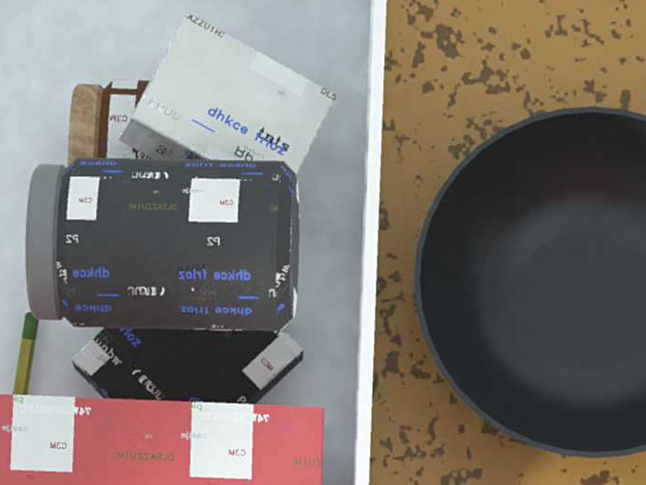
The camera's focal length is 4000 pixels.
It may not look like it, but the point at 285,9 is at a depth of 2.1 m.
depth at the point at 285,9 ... 2.1 m
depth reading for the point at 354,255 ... 2.07 m
